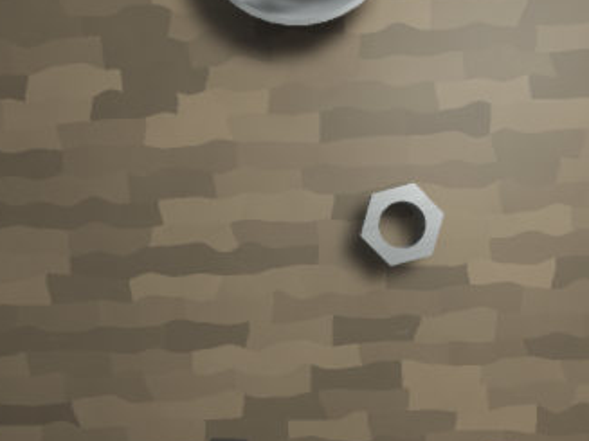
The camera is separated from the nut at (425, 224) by 23 centimetres.
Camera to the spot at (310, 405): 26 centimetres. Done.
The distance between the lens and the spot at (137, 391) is 27 centimetres.
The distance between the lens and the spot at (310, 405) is 26 centimetres.
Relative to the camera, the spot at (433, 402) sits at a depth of 25 centimetres.
